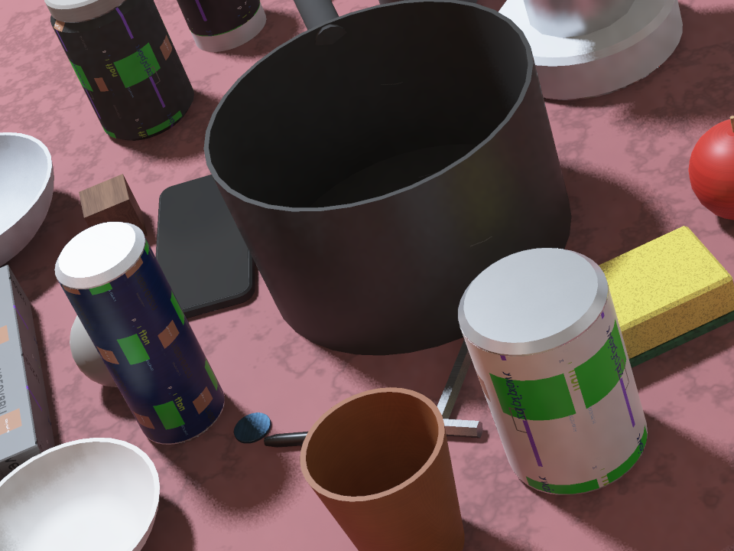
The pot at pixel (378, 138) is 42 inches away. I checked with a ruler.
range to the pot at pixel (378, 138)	42 inches
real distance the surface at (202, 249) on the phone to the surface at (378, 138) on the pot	5 inches
